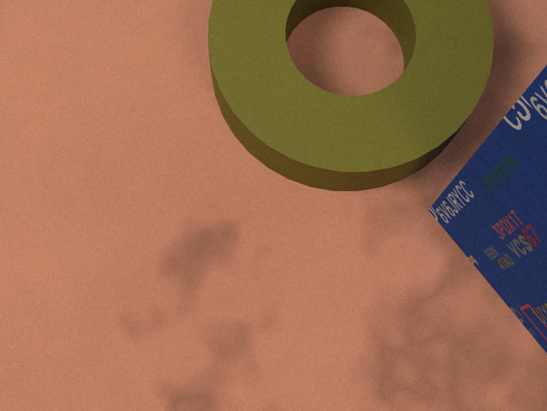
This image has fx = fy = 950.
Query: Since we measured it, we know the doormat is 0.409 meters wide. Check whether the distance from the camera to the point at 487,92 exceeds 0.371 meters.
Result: No
